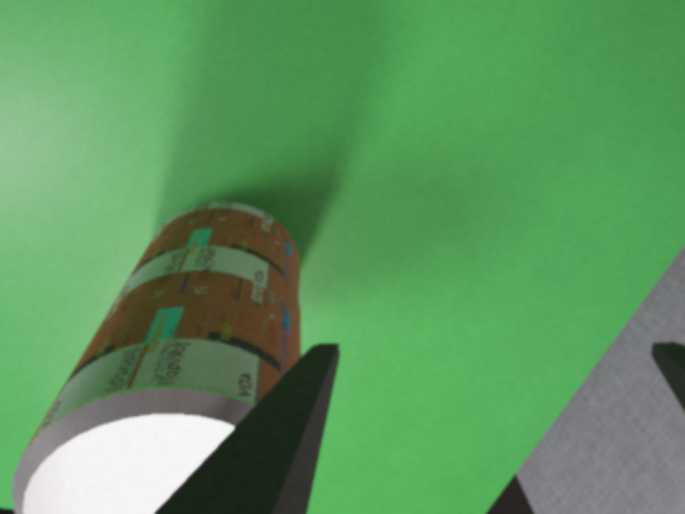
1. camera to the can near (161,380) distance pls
0.12 meters
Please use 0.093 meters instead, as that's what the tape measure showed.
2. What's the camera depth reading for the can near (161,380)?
0.093 meters
